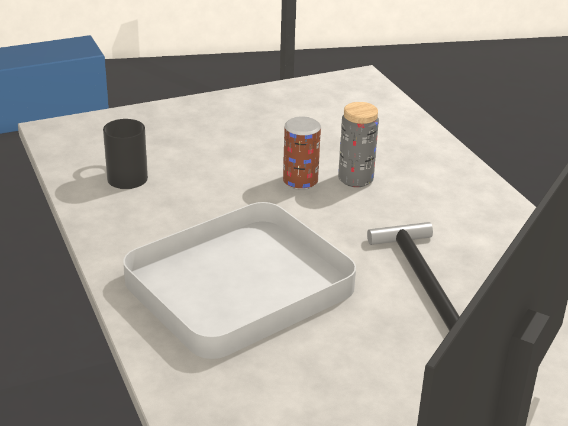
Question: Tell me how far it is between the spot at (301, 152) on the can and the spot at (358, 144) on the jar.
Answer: About 4.1 inches.

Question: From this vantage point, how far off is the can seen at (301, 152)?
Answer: About 71.1 inches.

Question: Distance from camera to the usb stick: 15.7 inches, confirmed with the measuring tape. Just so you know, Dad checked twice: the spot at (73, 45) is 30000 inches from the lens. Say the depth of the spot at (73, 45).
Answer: I think there's been a mix-up: it looks like 139.7 inches, not 30000 inches.

